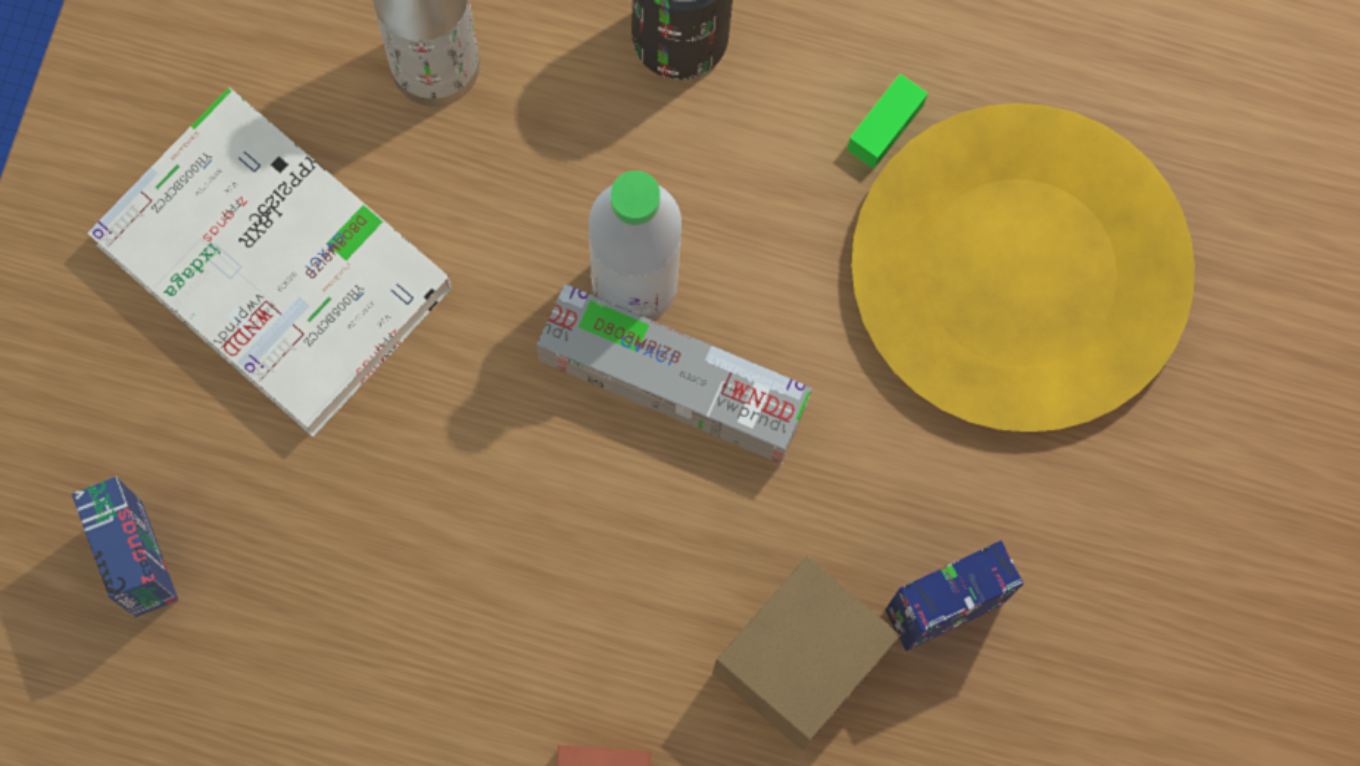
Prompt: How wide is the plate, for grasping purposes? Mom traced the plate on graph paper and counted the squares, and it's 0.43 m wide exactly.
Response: 0.43 m

